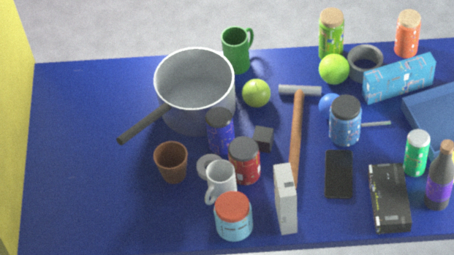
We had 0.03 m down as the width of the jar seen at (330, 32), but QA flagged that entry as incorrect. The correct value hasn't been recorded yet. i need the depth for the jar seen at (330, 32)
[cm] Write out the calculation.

Actual size ≈ 6.2 cm
Edge pixels: (319, 33), (343, 33)
Apparent size = 343 - 319 = 24 px
Focal length ≈ 980 px
Depth = focal length · actual size / apparent size = 980 · 6.2 / 24 = 253.2 cm
